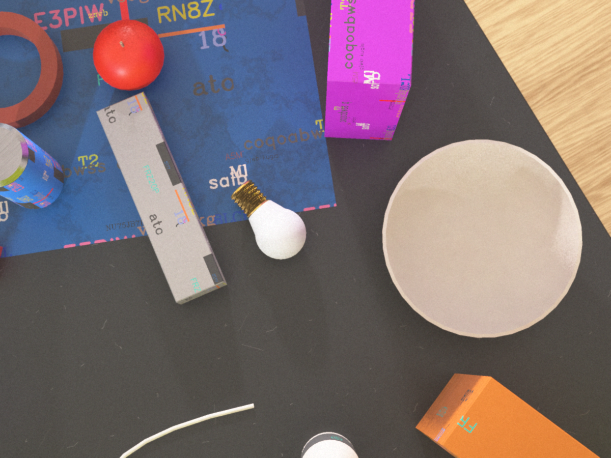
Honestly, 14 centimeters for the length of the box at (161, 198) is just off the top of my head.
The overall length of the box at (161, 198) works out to 18.8 centimeters.
